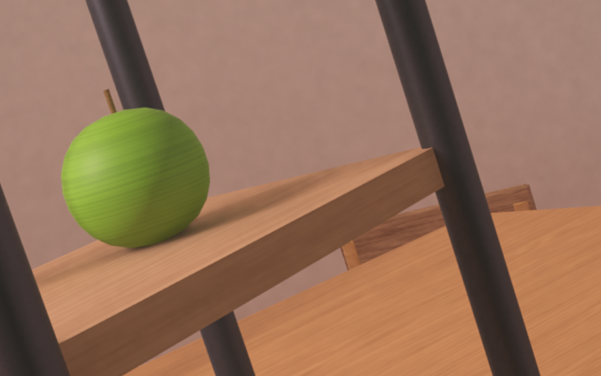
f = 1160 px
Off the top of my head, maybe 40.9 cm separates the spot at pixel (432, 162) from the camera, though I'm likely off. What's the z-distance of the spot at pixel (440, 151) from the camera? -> 49.8 cm
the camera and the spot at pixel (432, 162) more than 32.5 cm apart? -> yes
